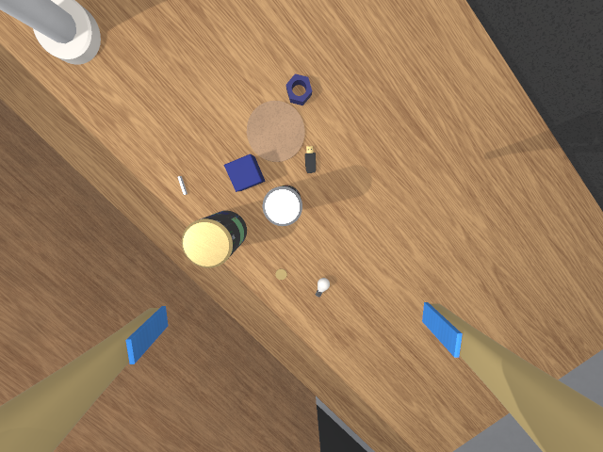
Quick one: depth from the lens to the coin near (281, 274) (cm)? Approx. 46.4 cm.
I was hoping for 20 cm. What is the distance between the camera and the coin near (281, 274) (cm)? Approx. 46.4 cm.
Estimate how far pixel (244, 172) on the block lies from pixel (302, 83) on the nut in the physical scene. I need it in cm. Approx. 17.9 cm.
